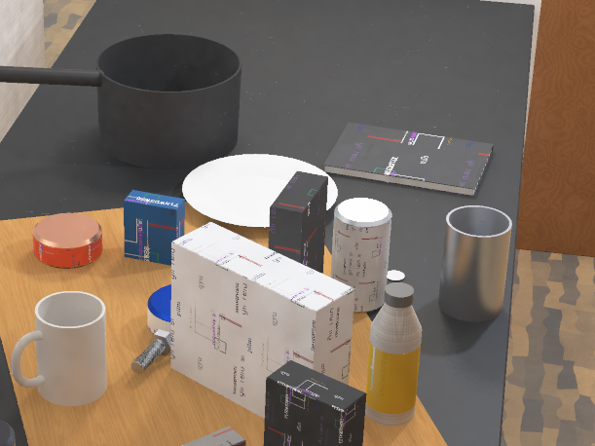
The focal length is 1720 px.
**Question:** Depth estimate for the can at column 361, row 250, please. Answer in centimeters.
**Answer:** 198 cm

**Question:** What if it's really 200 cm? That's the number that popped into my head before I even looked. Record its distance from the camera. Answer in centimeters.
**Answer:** 198 cm

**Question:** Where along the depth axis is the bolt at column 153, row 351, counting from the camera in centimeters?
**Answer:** 190 cm

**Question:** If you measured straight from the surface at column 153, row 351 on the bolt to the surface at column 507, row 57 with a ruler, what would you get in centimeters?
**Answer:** 101 cm

